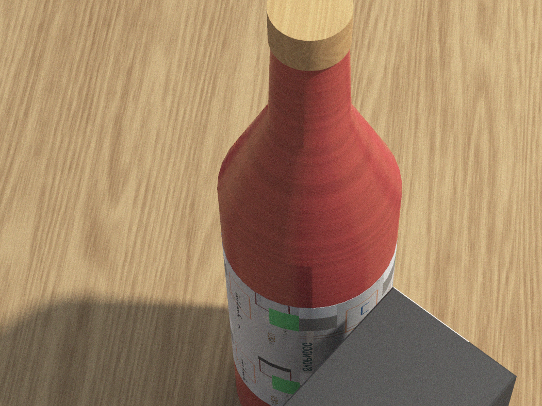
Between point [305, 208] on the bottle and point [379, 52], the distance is 32.2cm.
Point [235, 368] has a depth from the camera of 73cm.
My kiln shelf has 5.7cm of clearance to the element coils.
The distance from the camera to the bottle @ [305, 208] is 57cm.
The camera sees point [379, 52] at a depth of 87.4cm.
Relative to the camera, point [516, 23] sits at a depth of 88.4cm.
